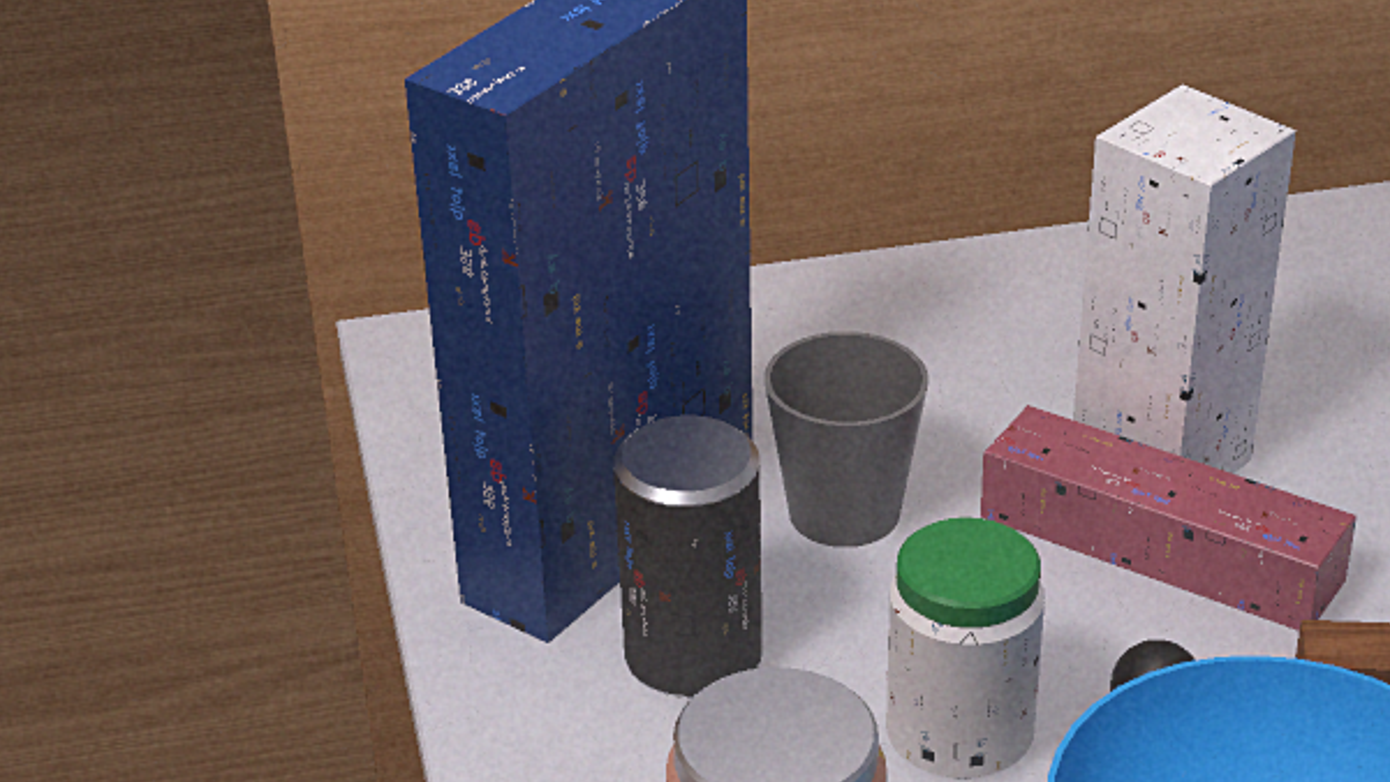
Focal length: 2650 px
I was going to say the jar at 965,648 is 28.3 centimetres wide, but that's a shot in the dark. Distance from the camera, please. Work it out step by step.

Physical size ~ 6.6 cm
Edges: (888, 645), (1038, 649)
Apparent size = sqrt((1038 - 888)**2 + (649 - 645)**2) = 150 px
Distance = focal length * physical size / apparent size = 2650 * 6.6 / 150 = 116.6 cm
